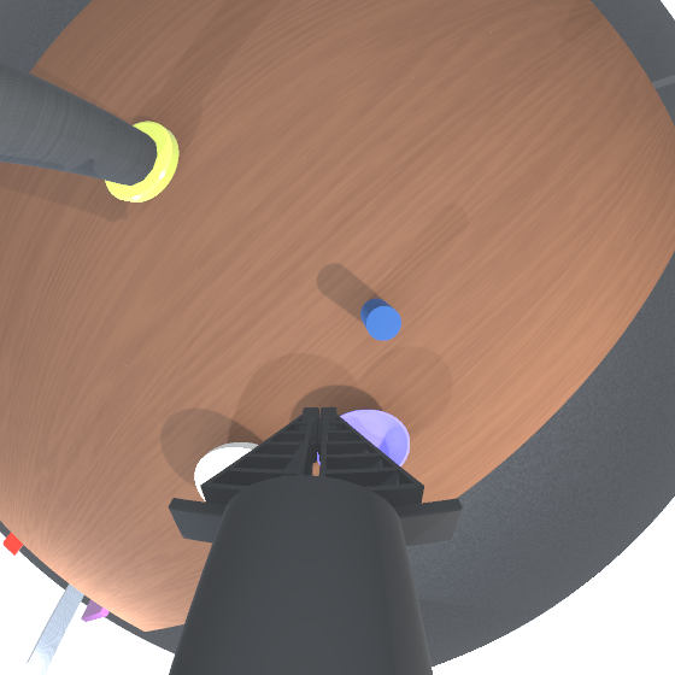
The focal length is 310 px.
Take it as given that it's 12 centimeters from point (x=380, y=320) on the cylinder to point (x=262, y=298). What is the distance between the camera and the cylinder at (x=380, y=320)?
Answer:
27.1 centimeters
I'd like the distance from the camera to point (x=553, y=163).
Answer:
27.2 centimeters
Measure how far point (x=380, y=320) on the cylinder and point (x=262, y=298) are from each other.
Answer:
12 centimeters
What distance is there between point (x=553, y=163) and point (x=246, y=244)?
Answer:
36.9 centimeters
